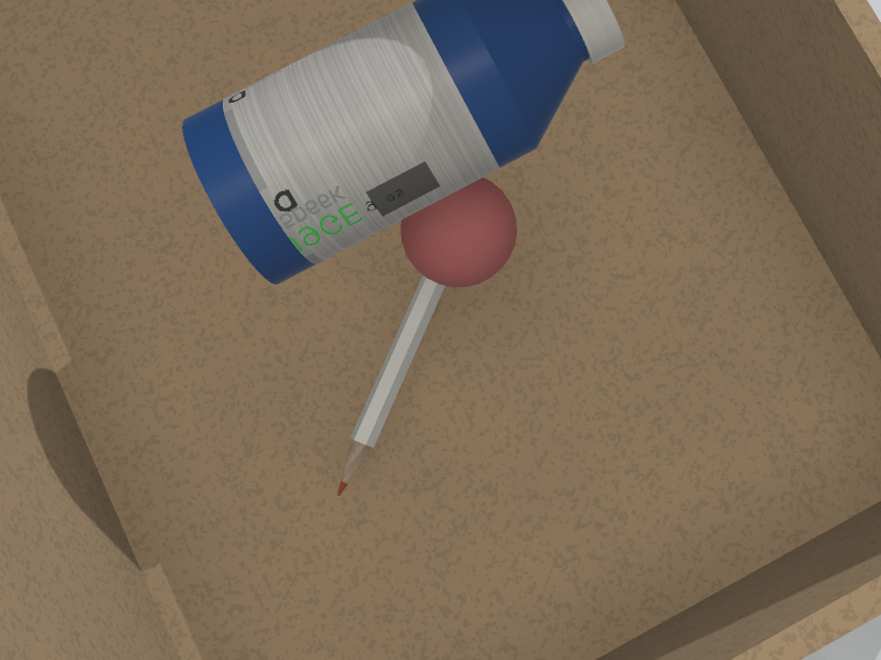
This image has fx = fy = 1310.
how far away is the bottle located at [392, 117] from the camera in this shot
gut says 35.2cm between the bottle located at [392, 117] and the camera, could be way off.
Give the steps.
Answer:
True size ≈ 6.2 cm
Edge pixels: (369, 24), (455, 190)
Apparent size = √((455 - 369)² + (190 - 24)²) = 187 px
Depth = focal length × true size / apparent size = 1310 × 6.2 / 187 = 43.4 cm
